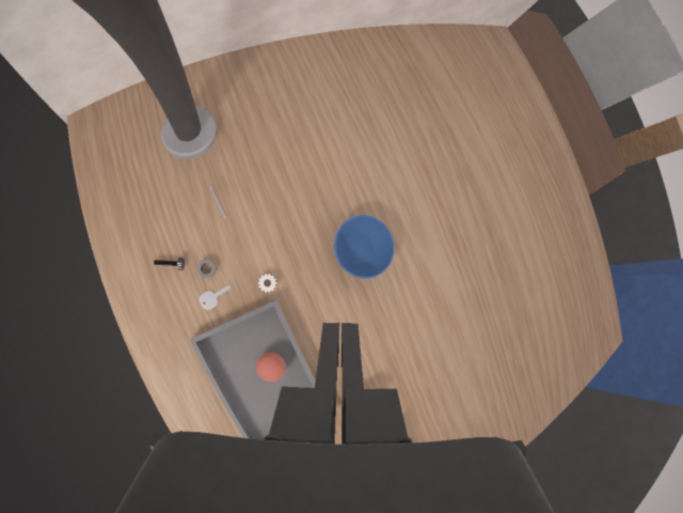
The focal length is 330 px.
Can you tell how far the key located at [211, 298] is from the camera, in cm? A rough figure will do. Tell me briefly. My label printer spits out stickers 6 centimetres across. Maybe 47 centimetres.
